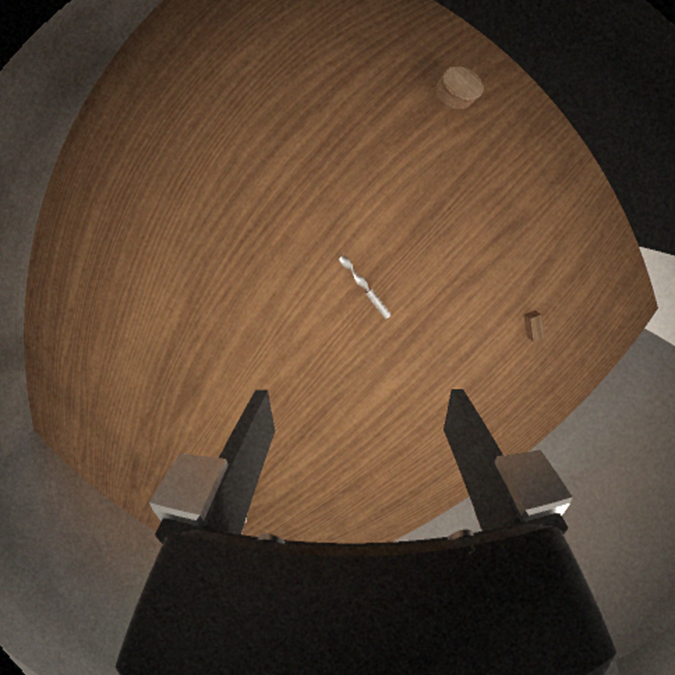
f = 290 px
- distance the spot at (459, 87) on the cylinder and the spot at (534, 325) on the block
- My estimate is 11.2 inches.
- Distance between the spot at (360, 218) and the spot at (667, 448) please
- 23.5 inches
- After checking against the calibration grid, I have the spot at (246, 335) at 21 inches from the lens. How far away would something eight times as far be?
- That would be 168 inches.
